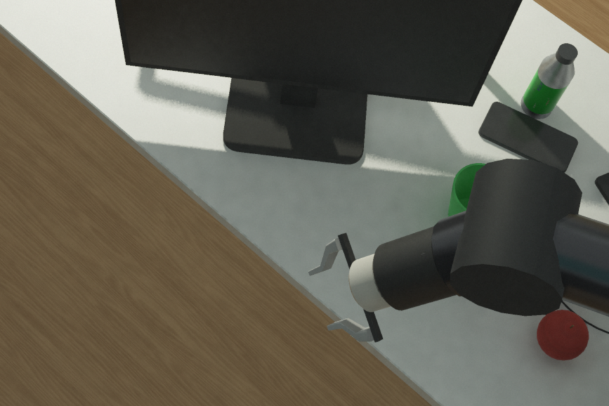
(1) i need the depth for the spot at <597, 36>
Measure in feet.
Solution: 8.2 feet.
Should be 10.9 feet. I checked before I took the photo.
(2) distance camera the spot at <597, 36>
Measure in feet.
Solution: 10.9 feet.
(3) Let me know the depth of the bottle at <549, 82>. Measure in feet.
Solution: 6 feet.
